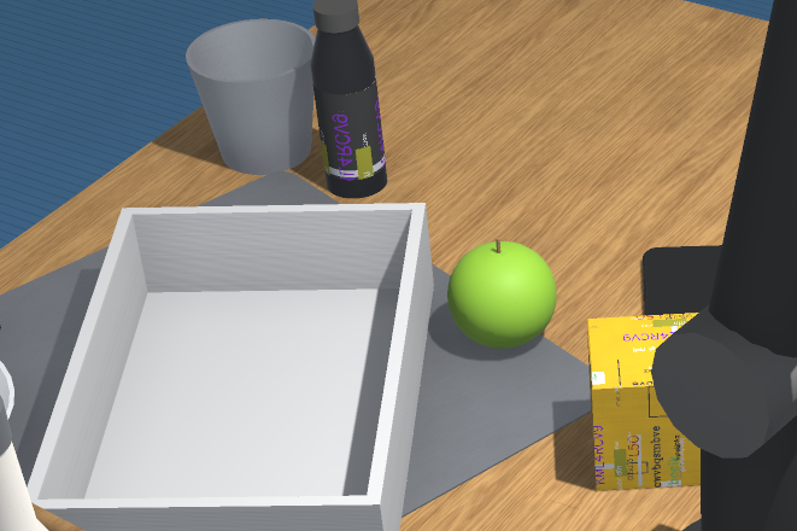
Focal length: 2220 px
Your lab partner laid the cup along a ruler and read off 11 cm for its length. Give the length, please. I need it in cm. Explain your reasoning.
Actual span ≈ 11.0 cm (as stated)
Answer: 11.0 cm
